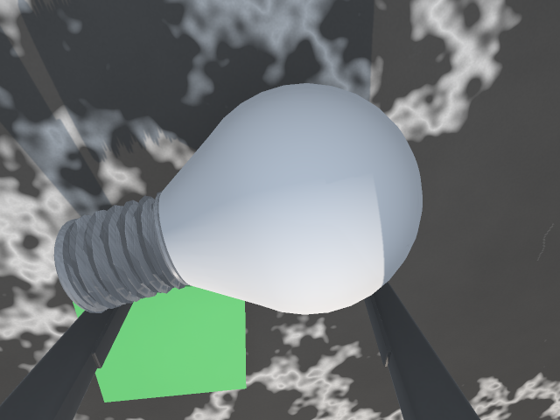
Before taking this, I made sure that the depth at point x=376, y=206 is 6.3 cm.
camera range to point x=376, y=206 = 6.3 cm
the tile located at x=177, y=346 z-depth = 14.1 cm
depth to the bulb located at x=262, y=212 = 6.2 cm
